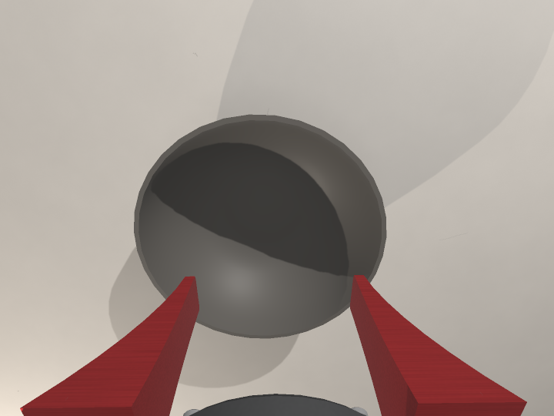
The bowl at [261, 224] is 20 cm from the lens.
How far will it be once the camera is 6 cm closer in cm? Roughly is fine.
14 cm.
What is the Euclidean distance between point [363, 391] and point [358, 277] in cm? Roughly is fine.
~23 cm.
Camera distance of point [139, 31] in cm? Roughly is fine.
~16 cm.
